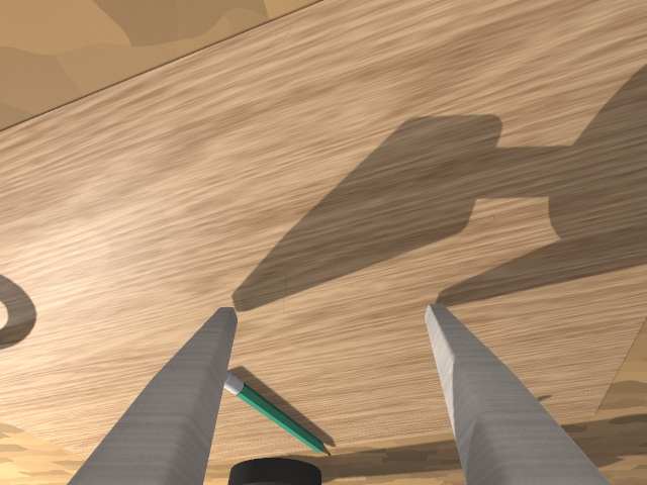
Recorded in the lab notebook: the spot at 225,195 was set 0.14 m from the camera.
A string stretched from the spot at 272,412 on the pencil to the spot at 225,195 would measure 0.208 m.
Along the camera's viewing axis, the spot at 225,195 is 0.14 m out.
